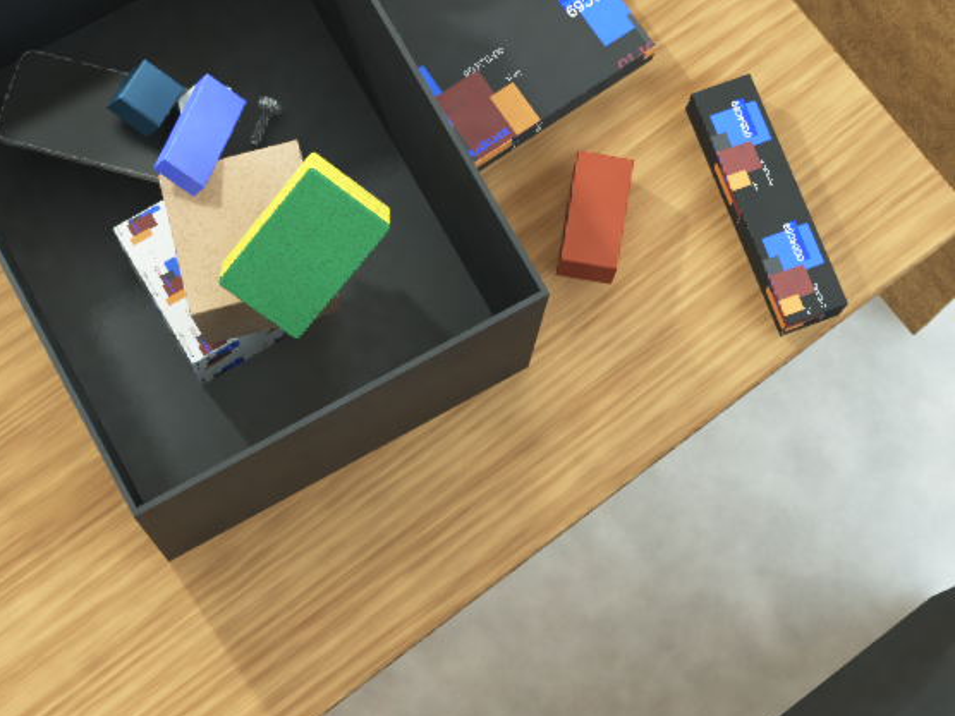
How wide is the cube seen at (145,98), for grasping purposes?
About 0.04 m.
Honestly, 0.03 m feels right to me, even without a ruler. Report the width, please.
About 0.04 m.
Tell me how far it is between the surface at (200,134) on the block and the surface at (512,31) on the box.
About 0.29 m.
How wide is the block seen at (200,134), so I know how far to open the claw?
About 0.04 m.
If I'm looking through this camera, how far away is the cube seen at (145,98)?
About 1.51 m.
